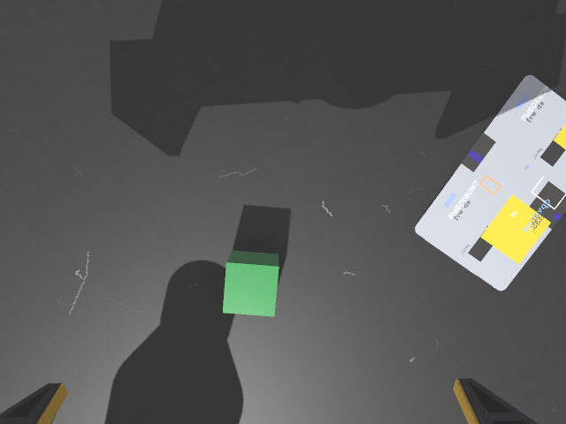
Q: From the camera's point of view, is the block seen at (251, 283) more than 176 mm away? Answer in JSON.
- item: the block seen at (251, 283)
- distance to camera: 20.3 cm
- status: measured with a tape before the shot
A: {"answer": true}
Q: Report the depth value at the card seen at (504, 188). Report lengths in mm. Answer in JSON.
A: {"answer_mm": 228}
